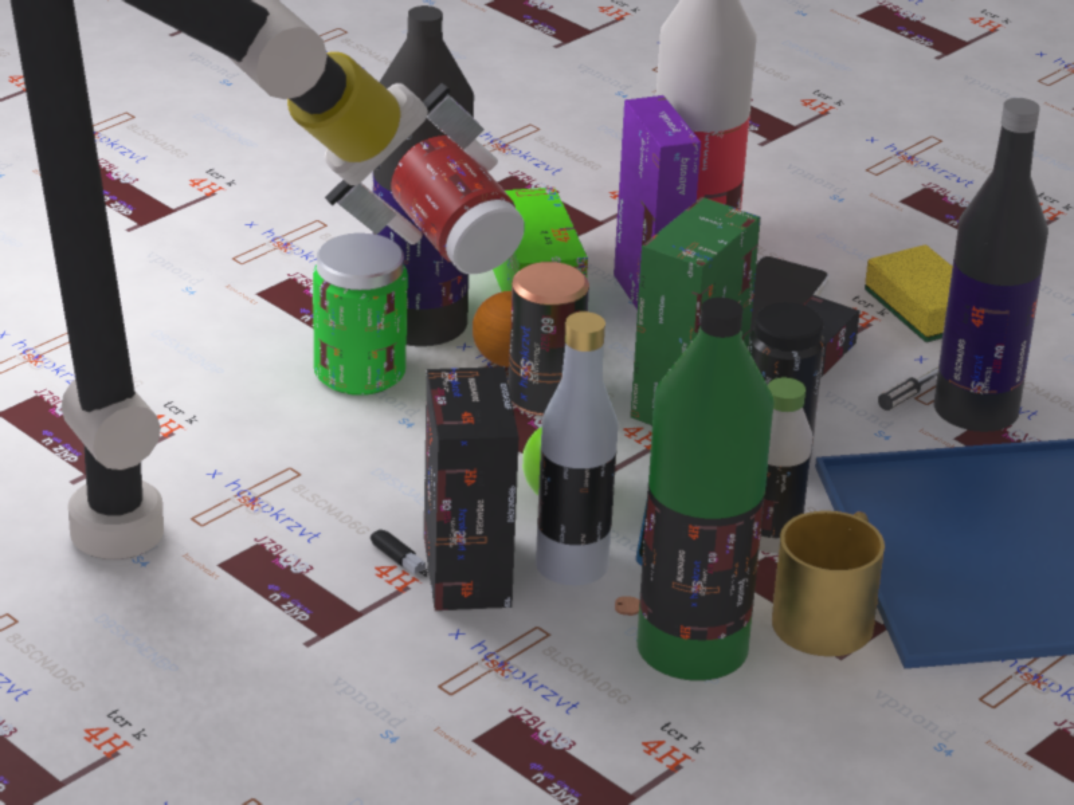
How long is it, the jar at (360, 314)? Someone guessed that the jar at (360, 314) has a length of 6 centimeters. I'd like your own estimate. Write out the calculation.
Depth ≈ 246.8 cm
Endpoints: (359, 234), (359, 395)
Span in the image = 395 - 234 = 161 px
Focal length ≈ 2830 px
Actual span = depth · span in the image / focal length = 246.8 · 161 / 2830 = 14.0 cm
